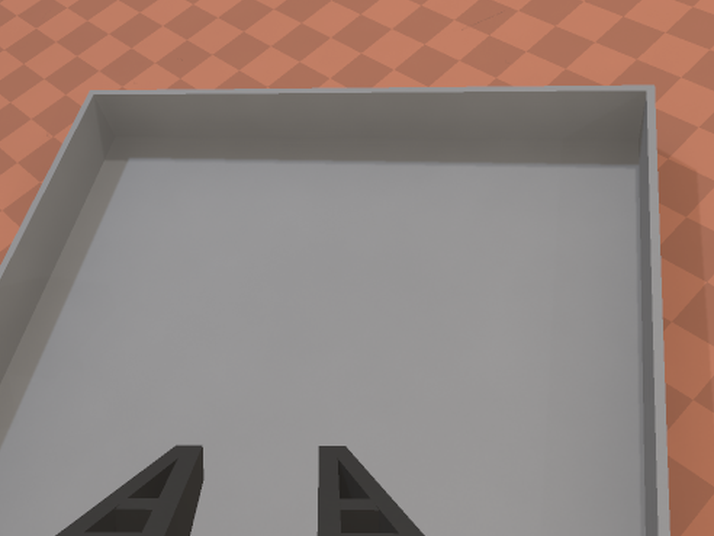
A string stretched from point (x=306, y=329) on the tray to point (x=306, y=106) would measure 9 centimetres.
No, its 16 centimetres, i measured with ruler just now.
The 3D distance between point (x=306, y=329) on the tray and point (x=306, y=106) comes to 16 centimetres.
